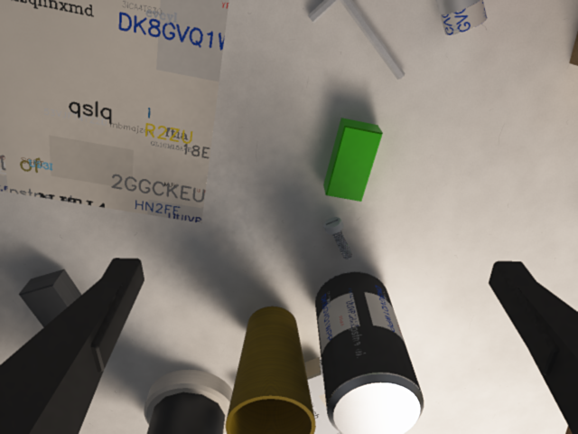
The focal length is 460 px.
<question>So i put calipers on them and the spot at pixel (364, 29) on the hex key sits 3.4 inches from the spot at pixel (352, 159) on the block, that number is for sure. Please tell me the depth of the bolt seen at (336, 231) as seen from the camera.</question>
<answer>14.3 inches.</answer>
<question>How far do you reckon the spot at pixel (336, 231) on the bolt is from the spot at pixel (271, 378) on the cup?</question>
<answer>4.8 inches.</answer>
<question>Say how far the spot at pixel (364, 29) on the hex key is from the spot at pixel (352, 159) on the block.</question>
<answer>3.4 inches.</answer>
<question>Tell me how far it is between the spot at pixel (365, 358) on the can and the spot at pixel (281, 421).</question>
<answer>4.2 inches.</answer>
